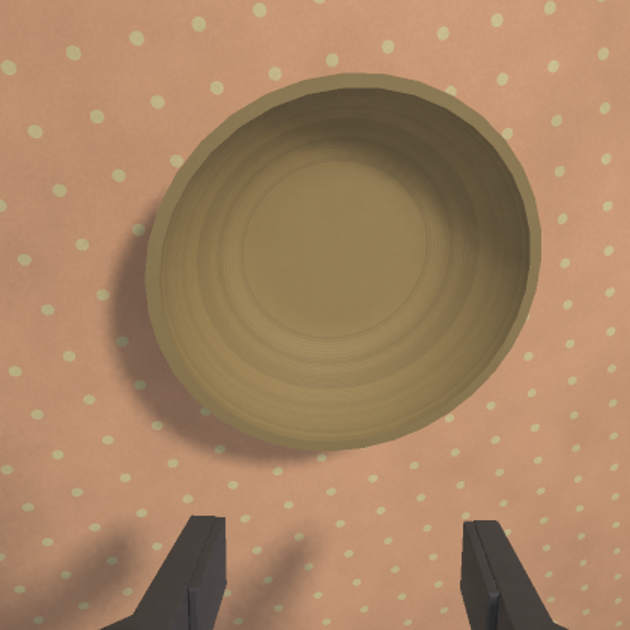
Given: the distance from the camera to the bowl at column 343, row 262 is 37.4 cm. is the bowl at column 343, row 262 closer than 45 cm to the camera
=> yes
